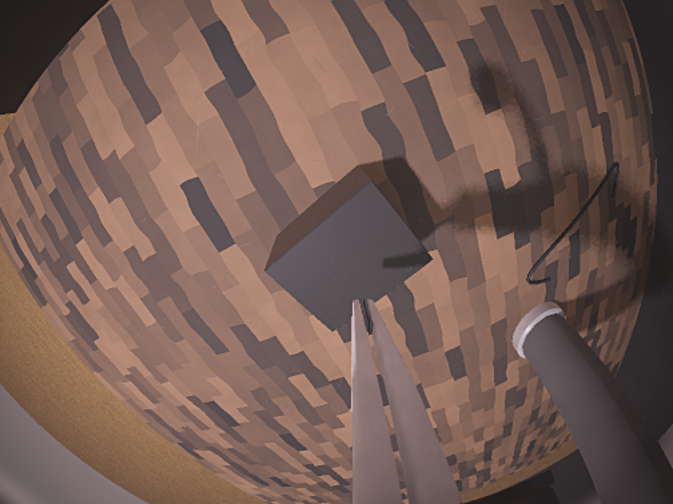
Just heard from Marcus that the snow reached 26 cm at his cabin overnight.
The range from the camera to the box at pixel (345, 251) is 20.5 cm.
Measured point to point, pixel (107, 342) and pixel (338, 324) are 36.7 cm apart.
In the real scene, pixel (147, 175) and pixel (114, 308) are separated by 20 cm, point to point.
